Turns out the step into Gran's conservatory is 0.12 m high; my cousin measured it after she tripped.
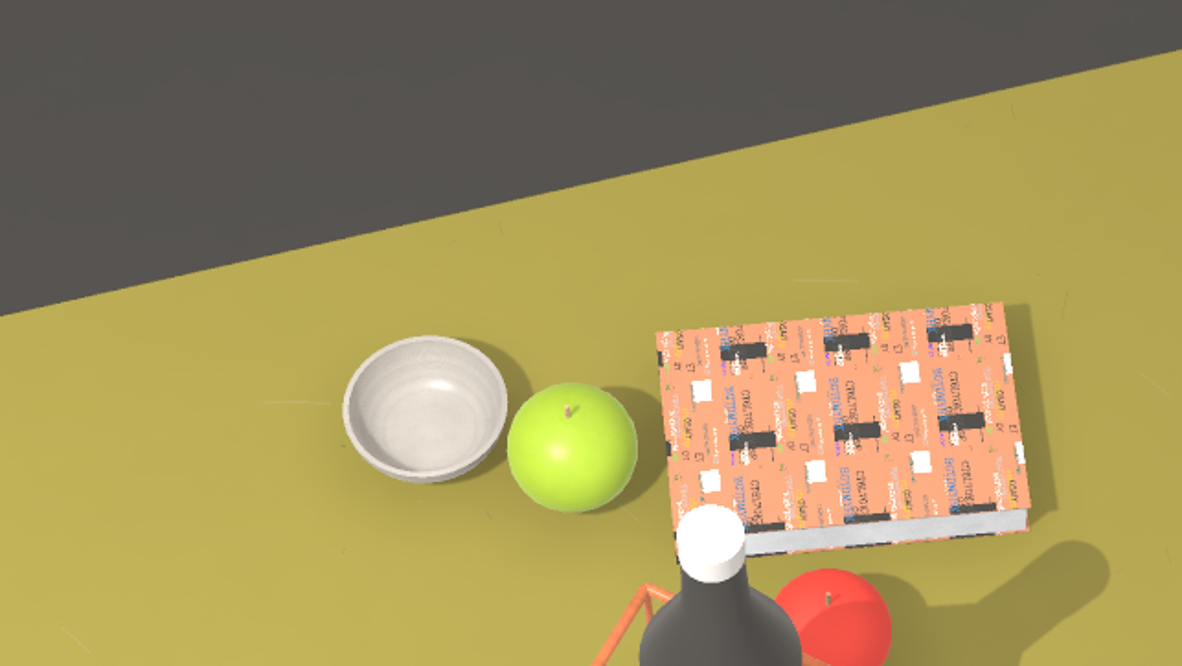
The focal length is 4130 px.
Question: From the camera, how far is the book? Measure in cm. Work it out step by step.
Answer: Real size ≈ 18.5 cm
Edges: (666, 448), (1017, 417)
Size in pixels = √((1017 − 666)² + (448 − 417)²) = 352 px
Depth = focal length × real size ÷ size in pixels = 4130 × 18.5 ÷ 352 = 217.1 cm
